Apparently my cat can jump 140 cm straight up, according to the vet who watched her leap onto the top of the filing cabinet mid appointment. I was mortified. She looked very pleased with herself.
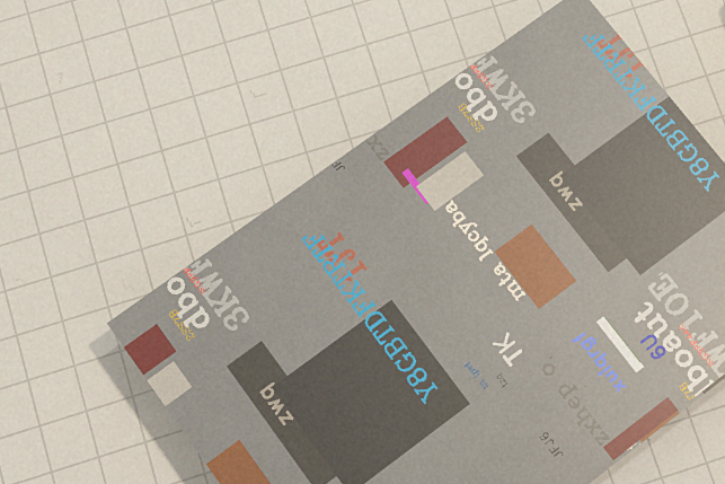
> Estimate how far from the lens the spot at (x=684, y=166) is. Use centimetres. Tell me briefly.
In camera coordinates, the spot at (x=684, y=166) has a depth of 41.1cm.
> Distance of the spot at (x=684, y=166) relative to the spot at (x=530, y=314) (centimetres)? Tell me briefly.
Straight-line distance, the spot at (x=530, y=314) to the spot at (x=684, y=166): 6.7cm.
